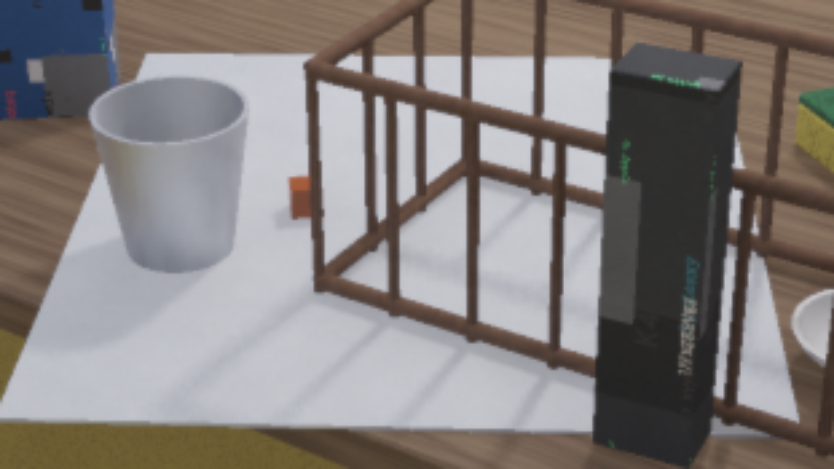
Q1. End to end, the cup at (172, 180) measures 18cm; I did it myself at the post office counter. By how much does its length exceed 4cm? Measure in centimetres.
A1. 14cm

